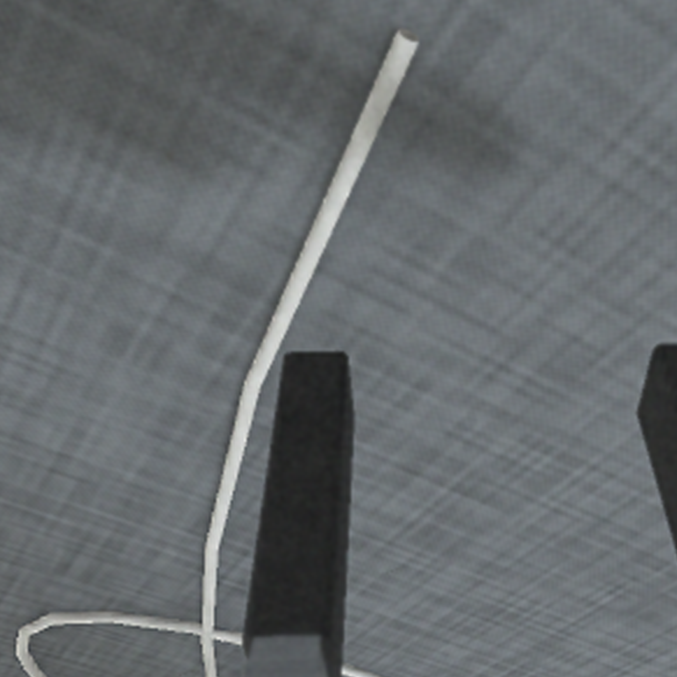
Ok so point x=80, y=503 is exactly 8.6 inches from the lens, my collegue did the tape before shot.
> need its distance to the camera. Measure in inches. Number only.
8.6
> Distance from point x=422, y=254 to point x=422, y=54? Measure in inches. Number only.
1.6
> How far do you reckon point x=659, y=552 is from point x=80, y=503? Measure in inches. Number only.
6.1
